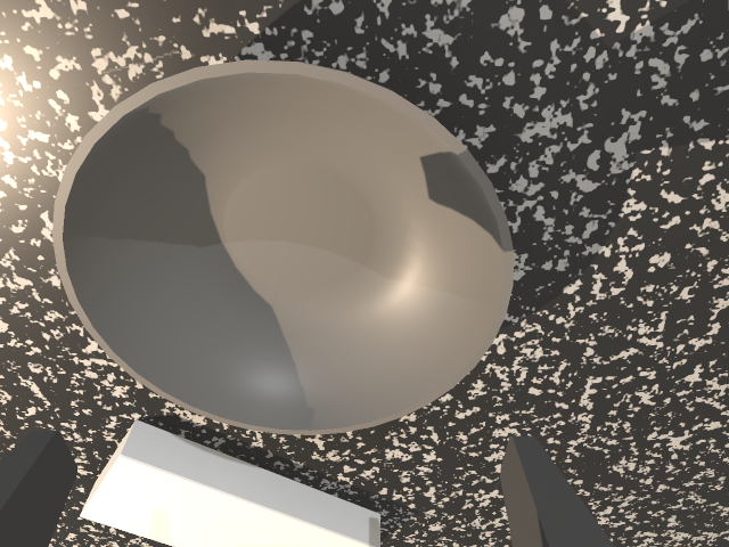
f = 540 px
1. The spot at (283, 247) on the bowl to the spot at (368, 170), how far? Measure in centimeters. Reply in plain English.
The distance from the spot at (283, 247) on the bowl to the spot at (368, 170) is 4.7 cm.
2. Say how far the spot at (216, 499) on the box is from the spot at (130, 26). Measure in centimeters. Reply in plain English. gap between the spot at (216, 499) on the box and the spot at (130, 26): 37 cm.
Straight-line distance, the spot at (216, 499) on the box to the spot at (130, 26): 37 cm.
